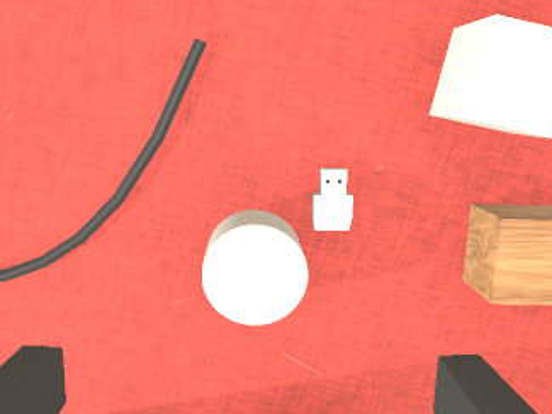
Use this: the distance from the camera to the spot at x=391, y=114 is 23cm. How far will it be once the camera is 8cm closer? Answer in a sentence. That would be 15cm.
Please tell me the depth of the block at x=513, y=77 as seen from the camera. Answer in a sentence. It's 19cm away.
